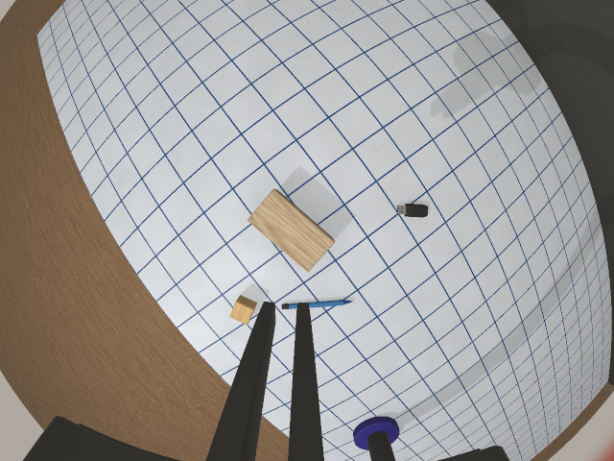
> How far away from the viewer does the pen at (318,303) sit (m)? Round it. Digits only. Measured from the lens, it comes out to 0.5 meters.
0.5
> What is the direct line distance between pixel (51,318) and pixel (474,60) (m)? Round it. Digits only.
3.59
